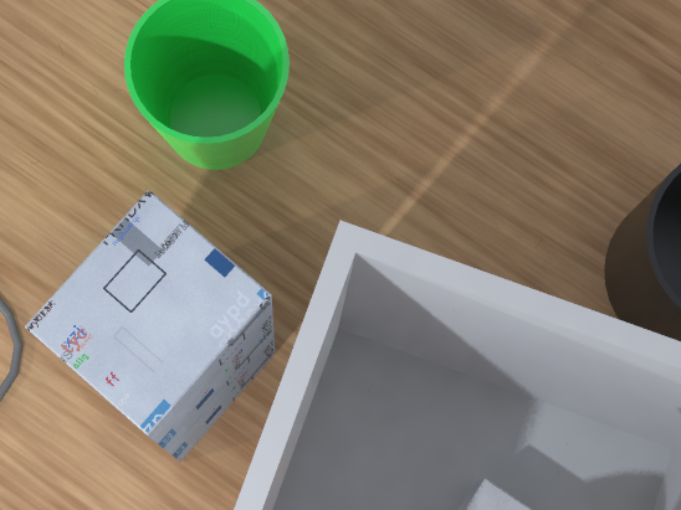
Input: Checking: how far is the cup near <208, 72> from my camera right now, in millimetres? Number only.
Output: 854
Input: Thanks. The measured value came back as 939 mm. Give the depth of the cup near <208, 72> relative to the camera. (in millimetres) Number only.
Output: 939
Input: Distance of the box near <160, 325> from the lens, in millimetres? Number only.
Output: 700
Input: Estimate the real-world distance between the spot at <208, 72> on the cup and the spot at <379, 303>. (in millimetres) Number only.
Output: 221
